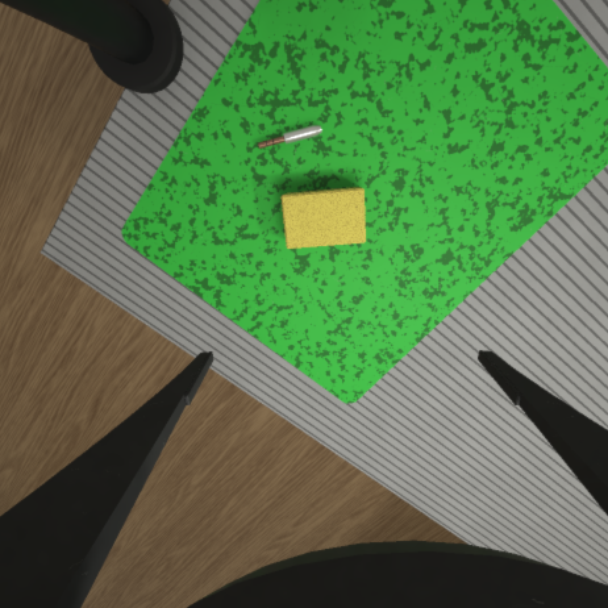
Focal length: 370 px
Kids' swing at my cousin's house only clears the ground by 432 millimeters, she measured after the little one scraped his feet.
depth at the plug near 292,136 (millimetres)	403
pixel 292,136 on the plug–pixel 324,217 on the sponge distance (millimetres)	93
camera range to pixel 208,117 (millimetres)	412
